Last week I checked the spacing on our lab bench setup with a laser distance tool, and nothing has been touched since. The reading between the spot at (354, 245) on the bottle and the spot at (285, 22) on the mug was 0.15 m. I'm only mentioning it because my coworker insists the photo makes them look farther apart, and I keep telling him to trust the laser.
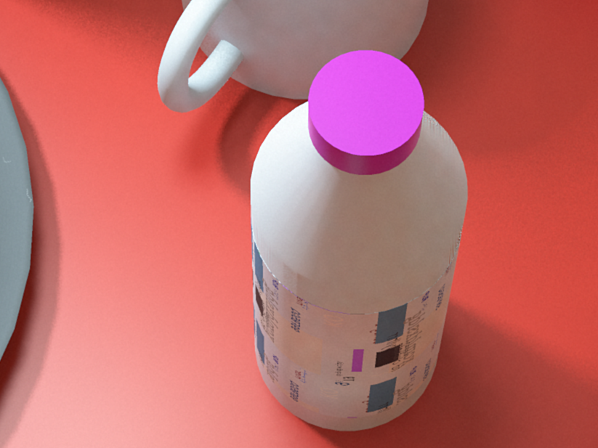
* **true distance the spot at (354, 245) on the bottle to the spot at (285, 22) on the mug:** 0.15 m
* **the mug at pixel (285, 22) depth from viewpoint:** 0.8 m
